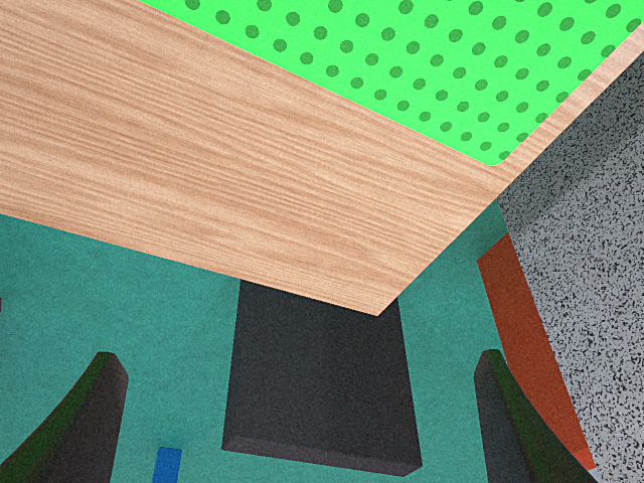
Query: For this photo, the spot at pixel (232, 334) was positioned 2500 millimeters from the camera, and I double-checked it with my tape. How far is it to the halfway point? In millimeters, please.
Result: 1250
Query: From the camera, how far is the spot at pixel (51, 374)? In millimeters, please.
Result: 2769
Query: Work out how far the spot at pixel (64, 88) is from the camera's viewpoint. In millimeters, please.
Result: 339
